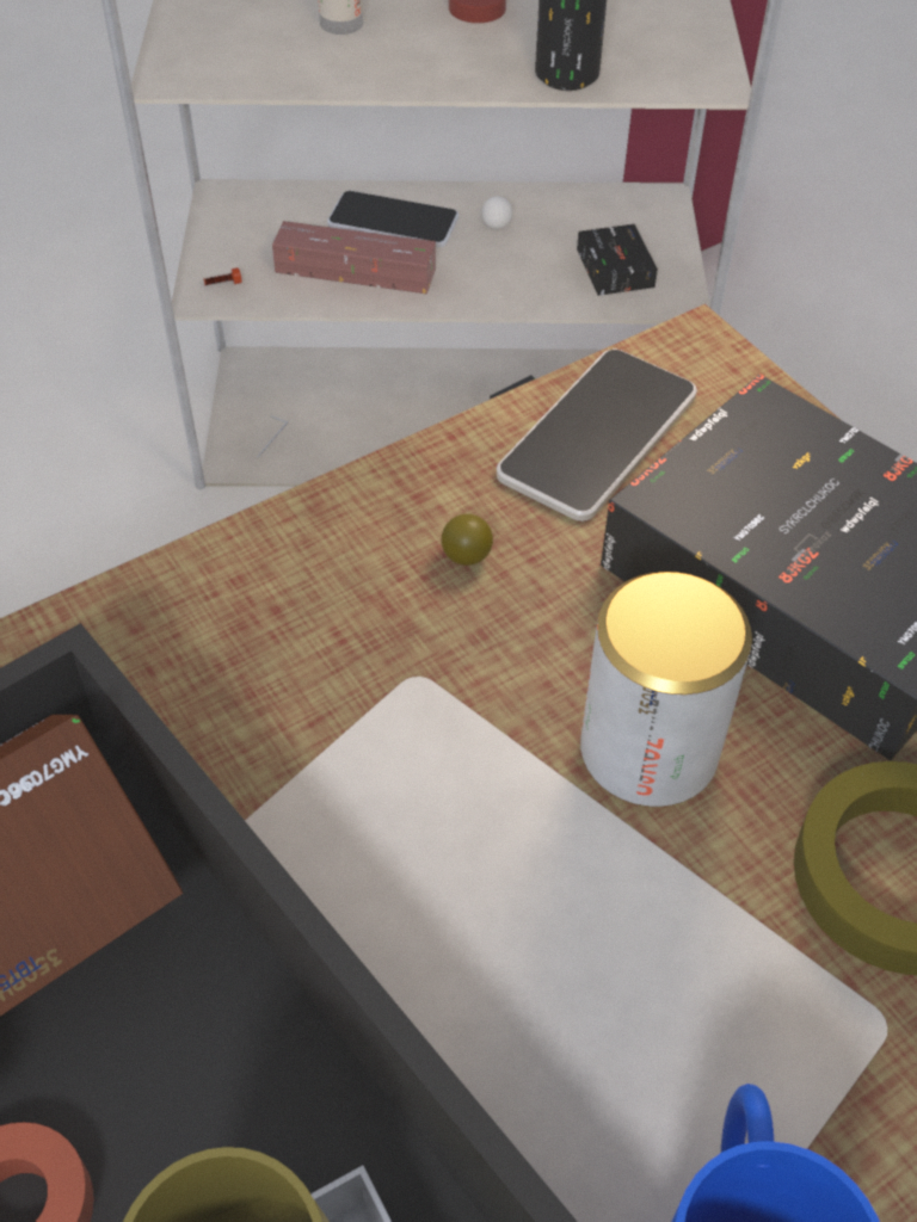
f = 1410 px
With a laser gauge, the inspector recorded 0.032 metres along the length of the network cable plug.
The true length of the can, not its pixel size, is 0.125 metres.
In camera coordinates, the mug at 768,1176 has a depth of 0.54 metres.
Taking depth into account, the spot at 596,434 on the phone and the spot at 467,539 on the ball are 0.136 metres apart.
